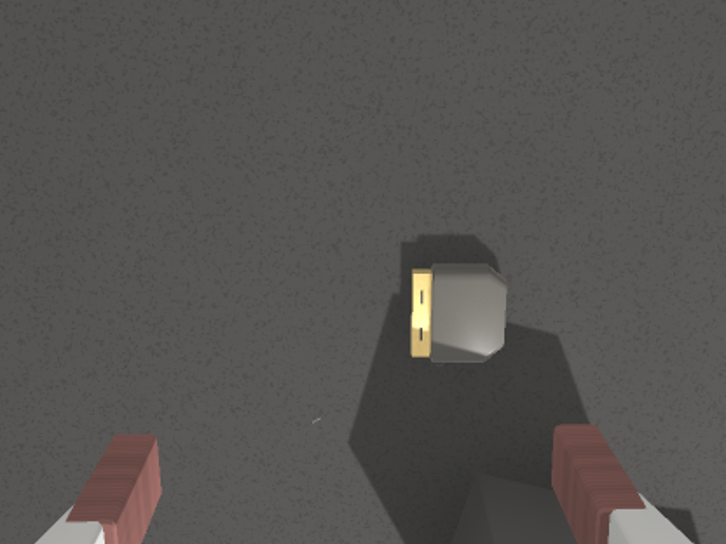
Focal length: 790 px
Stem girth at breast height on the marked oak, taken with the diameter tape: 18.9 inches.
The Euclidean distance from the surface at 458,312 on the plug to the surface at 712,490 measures 4.7 inches.
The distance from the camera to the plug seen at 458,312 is 10.2 inches.
